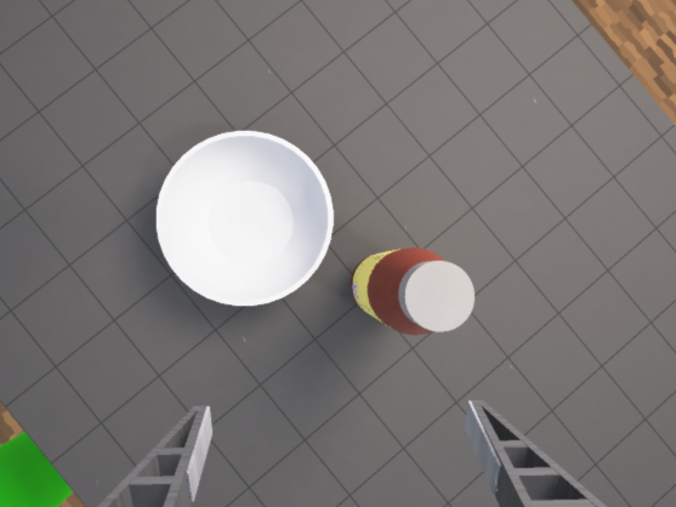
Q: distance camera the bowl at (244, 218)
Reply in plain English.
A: It's roughly 328 mm from the lens.
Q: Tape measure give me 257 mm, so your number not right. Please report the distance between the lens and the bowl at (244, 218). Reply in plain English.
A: No need to estimate: it's 257 mm.
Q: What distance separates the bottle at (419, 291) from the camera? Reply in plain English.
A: The camera is 155 mm from the bottle at (419, 291).
